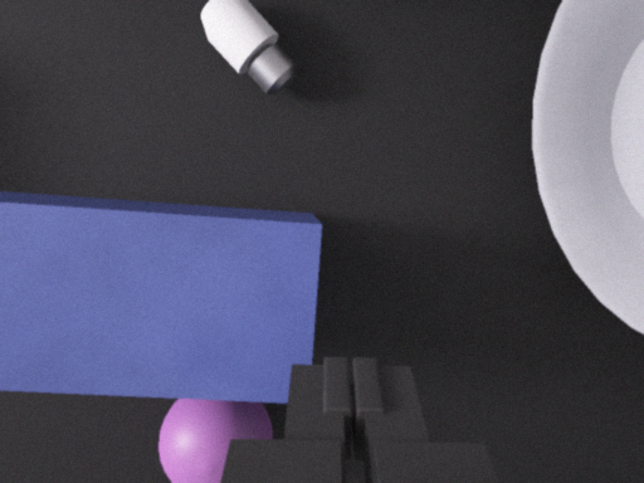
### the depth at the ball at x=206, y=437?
approx. 164 millimeters

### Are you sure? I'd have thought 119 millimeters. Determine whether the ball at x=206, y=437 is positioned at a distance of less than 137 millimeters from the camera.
no

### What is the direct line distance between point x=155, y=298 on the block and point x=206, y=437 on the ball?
approx. 56 millimeters

